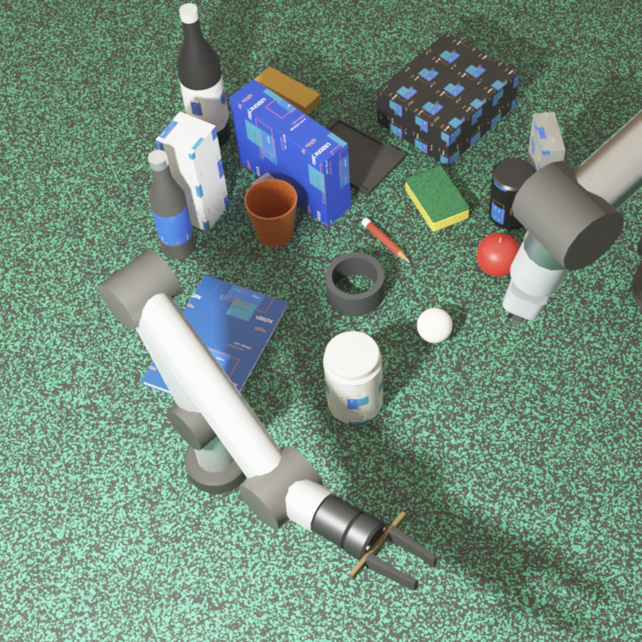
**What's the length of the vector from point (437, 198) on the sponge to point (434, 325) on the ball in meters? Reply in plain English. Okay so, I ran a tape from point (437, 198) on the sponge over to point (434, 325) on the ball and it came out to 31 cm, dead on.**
The direct distance between point (437, 198) on the sponge and point (434, 325) on the ball works out to 0.31 metres.

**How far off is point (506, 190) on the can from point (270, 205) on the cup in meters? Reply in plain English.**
The straight-line distance between point (270, 205) on the cup and point (506, 190) on the can is 0.45 metres.

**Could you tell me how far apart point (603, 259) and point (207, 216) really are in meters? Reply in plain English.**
The straight-line distance between point (603, 259) and point (207, 216) is 0.75 metres.

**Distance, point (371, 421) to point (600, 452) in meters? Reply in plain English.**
Straight-line distance, point (371, 421) to point (600, 452): 0.39 metres.

